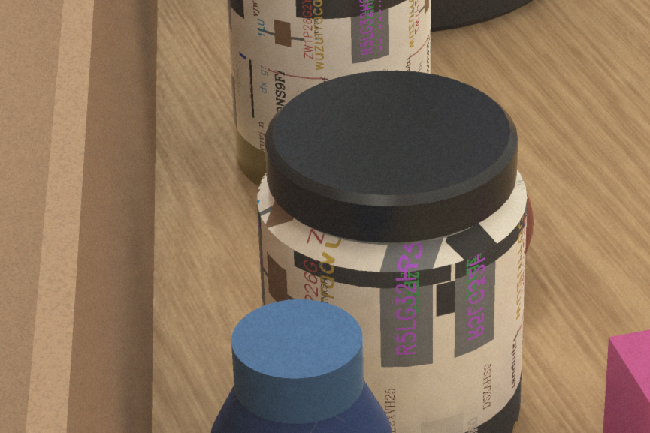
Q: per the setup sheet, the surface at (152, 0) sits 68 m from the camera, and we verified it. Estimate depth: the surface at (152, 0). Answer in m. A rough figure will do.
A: 68 m can't be right. It looks like about 0.78 m.
